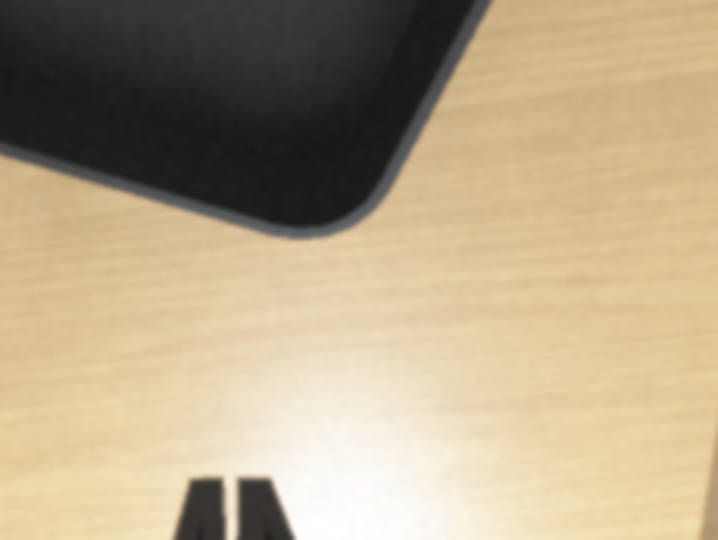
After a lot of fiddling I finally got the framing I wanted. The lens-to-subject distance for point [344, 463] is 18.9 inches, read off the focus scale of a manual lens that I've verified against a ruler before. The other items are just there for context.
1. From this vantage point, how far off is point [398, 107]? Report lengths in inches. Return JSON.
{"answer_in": 14}
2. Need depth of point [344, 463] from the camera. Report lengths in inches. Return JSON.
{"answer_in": 18.9}
